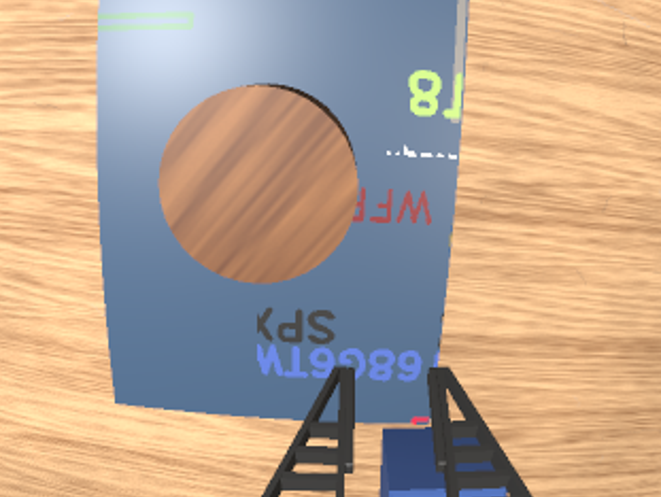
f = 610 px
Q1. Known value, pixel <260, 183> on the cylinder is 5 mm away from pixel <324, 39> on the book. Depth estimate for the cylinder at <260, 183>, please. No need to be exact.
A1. ~17 cm

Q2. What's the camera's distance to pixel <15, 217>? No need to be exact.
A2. ~21 cm

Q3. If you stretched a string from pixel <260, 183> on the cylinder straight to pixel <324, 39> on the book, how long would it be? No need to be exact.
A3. 5 mm can't be right. It looks like about 5 cm.

